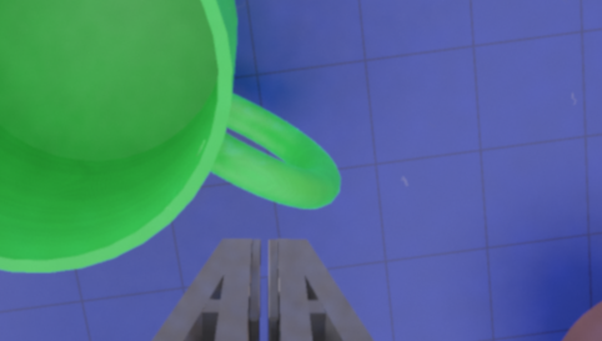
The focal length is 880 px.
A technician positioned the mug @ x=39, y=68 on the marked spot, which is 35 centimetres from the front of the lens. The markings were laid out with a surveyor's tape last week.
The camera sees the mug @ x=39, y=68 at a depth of 35 centimetres.
